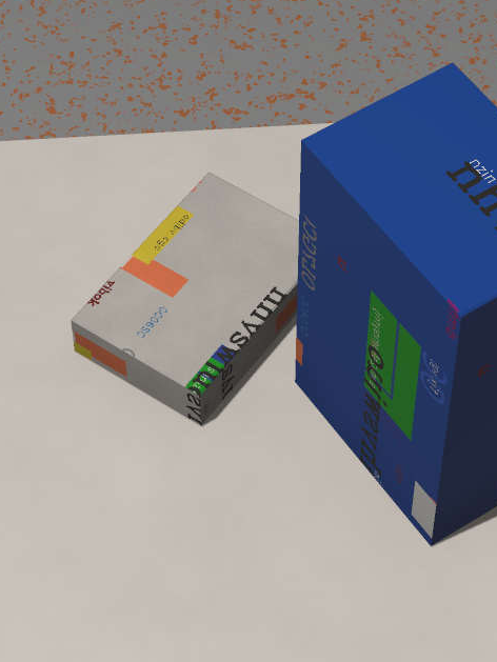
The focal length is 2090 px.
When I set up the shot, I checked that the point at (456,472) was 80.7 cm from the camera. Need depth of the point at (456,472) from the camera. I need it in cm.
In camera coordinates, the point at (456,472) has a depth of 80.7 cm.
